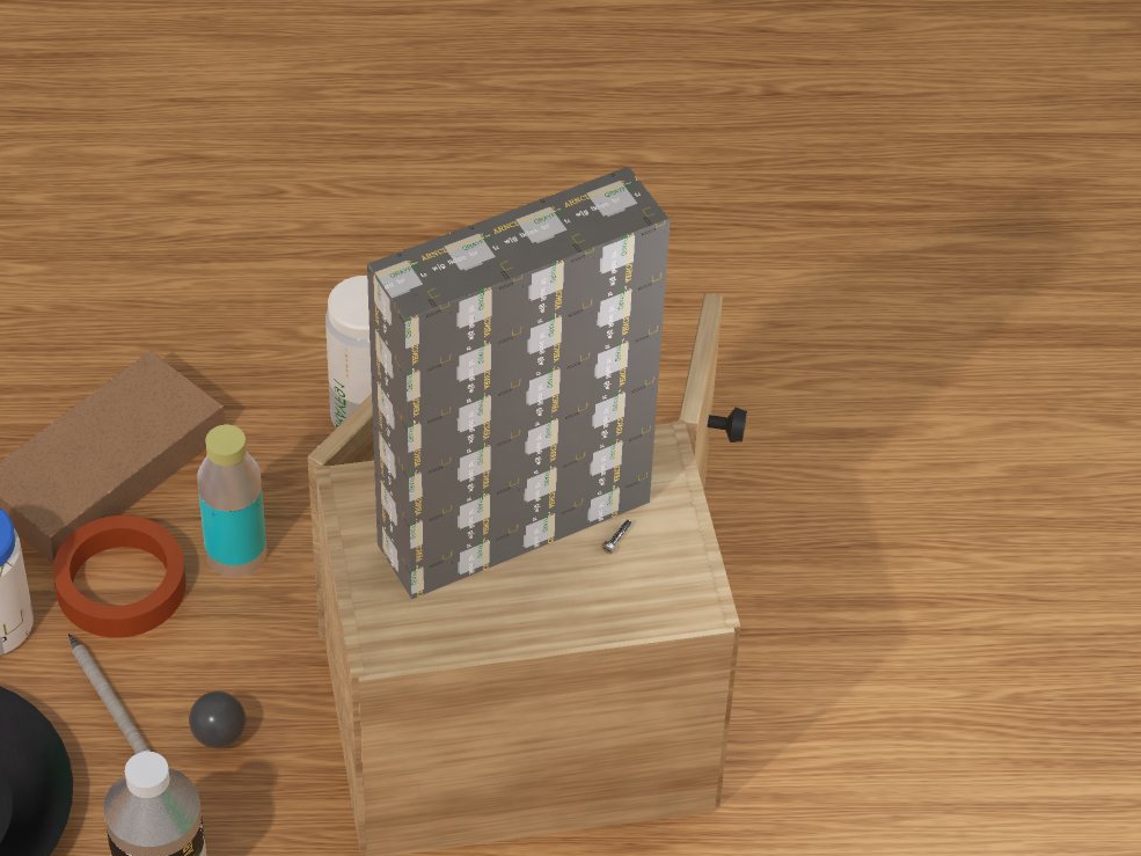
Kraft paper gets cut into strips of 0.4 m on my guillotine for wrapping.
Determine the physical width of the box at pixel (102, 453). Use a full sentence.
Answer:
Width-wise, the box at pixel (102, 453) comes in at 0.09 m.
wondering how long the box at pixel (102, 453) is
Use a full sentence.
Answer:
The true length of the box at pixel (102, 453), not its pixel size, is 0.19 m.
